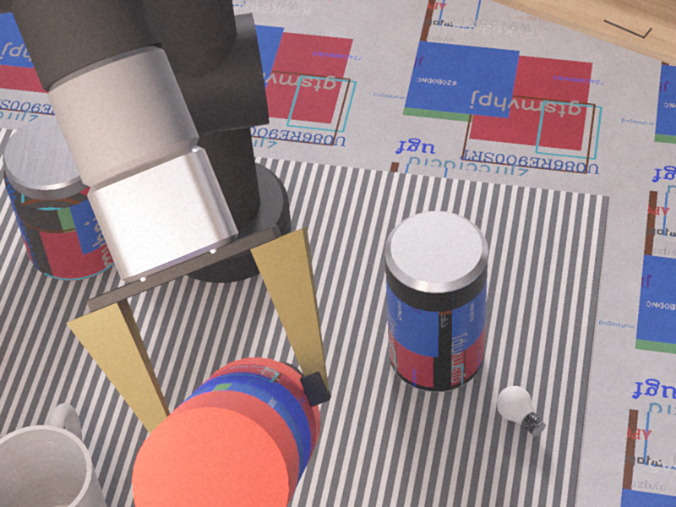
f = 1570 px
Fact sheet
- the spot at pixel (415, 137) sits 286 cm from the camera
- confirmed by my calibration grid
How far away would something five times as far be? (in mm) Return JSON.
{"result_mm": 14300}
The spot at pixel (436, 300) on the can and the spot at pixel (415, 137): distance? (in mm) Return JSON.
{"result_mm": 1667}
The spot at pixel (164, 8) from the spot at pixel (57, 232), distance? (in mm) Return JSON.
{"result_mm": 257}
